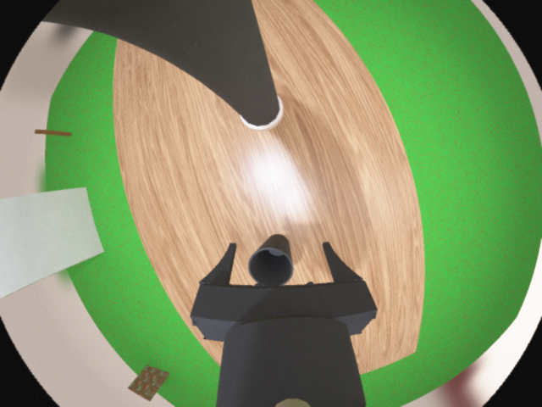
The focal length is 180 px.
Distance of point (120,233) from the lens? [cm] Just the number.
126.2
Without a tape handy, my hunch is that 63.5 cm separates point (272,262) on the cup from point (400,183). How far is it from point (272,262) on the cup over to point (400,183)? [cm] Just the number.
32.6
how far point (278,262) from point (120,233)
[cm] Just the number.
167.3
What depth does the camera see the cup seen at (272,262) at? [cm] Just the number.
35.5
